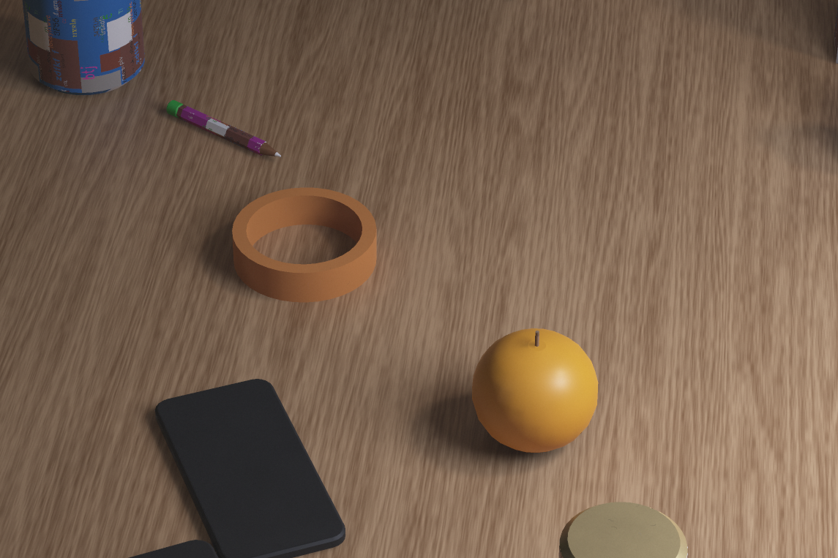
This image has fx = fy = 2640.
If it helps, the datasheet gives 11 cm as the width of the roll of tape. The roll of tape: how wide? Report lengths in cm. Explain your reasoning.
True size = 11.0 cm (from the question)
No estimate is needed, so the answer is 11.0 cm.
